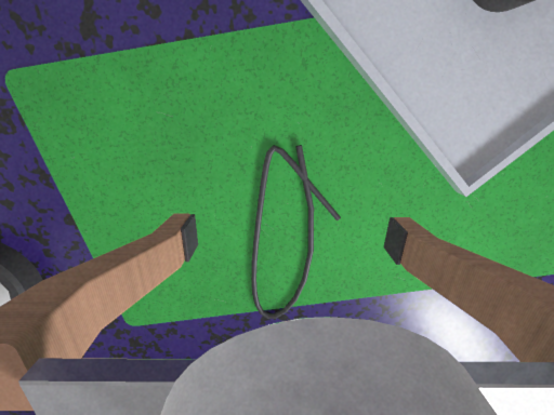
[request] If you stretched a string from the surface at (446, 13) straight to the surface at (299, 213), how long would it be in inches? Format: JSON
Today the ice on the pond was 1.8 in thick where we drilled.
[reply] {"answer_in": 6.5}
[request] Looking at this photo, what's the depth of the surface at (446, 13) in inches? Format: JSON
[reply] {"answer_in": 6.4}
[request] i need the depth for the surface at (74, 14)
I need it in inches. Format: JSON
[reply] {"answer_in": 6.4}
